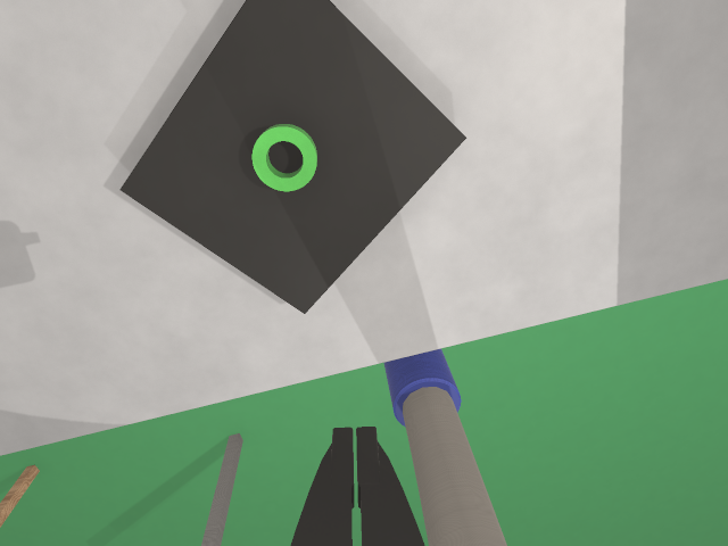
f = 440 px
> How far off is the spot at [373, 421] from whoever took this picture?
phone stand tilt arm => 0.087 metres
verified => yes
approximately 1.799 metres
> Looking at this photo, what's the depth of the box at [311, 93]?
approximately 0.378 metres
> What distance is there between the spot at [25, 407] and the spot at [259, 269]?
approximately 0.371 metres
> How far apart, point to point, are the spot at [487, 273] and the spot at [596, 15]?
approximately 0.272 metres
